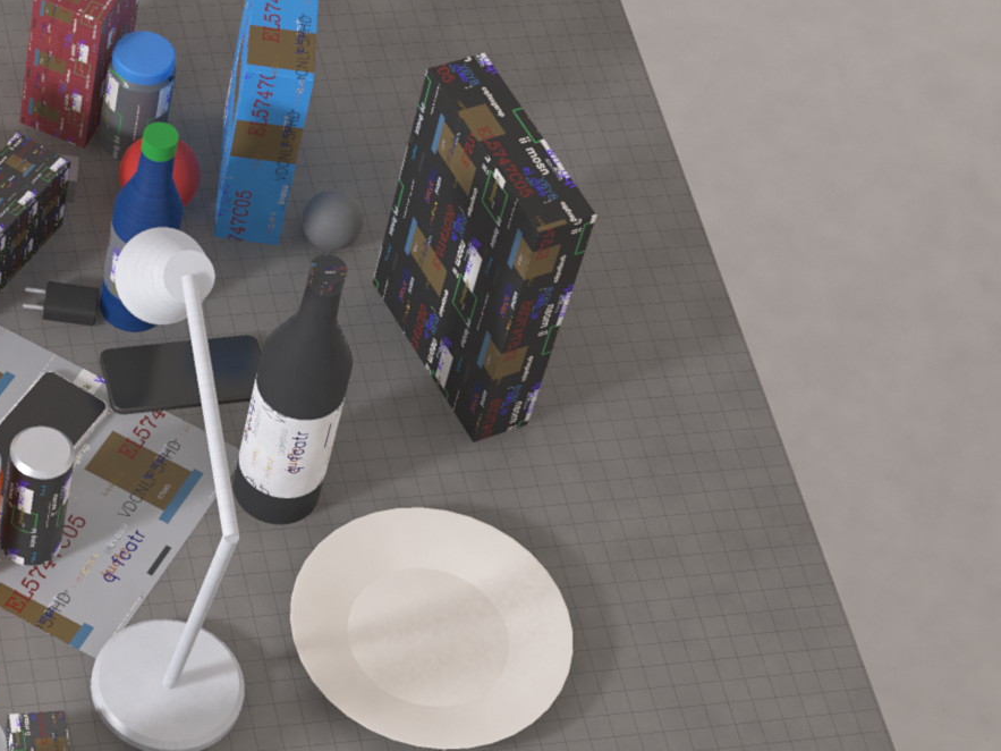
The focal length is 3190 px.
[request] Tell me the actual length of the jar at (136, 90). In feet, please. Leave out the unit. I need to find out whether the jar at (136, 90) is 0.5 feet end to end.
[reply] 0.4
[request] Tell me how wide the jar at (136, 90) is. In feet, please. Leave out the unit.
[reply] 0.2
